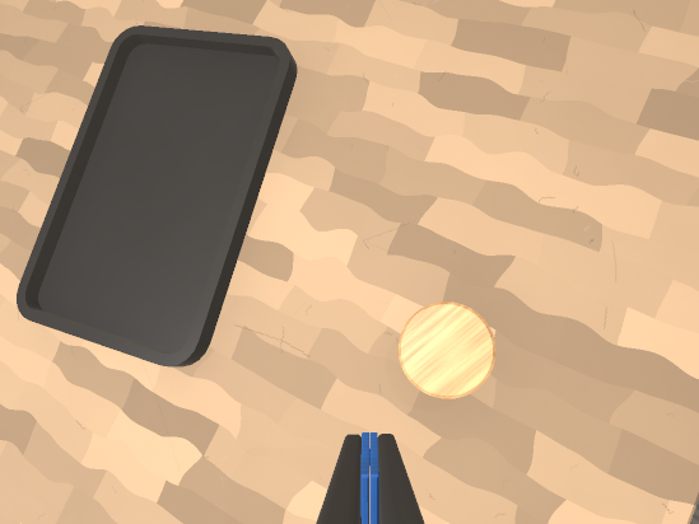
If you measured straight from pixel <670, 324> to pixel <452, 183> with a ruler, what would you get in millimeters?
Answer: 133
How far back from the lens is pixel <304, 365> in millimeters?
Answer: 243
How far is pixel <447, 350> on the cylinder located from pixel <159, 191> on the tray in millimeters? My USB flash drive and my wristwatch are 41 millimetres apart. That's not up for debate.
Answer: 226
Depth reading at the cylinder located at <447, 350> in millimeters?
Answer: 178
